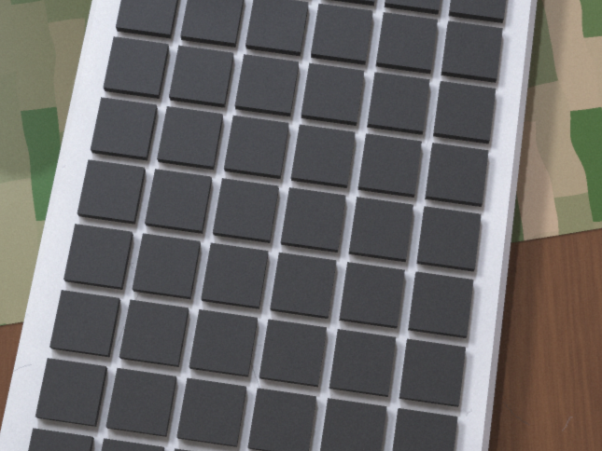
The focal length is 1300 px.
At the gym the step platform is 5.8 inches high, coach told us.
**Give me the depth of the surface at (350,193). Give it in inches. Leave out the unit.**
14.4

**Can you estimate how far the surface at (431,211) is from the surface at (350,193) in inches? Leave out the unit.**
0.9

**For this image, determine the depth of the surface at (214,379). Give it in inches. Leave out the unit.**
13.9

